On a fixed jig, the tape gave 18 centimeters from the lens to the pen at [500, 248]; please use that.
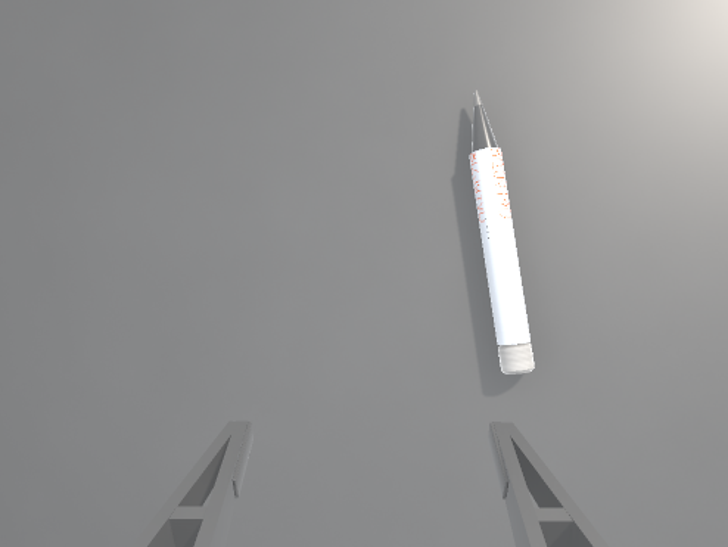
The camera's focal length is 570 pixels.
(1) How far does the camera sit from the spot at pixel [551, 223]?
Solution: 18.8 centimeters.
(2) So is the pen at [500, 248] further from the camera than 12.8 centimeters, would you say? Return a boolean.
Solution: True
